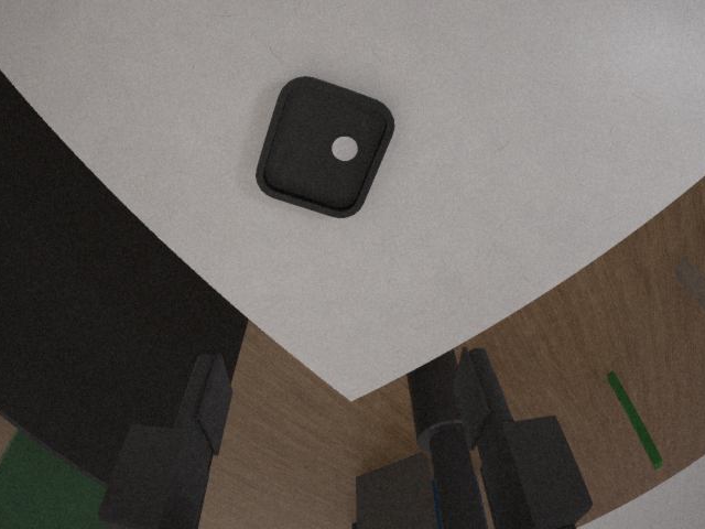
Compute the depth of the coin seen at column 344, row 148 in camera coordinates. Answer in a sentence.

The camera depth at the coin seen at column 344, row 148 is 318 mm.

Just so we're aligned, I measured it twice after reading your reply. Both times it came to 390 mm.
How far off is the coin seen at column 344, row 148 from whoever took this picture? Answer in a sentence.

The coin seen at column 344, row 148 sits 390 mm from the camera.

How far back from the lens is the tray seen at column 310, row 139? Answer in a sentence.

The tray seen at column 310, row 139 sits 386 mm from the camera.

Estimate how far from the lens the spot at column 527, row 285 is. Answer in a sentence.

In camera coordinates, the spot at column 527, row 285 has a depth of 497 mm.

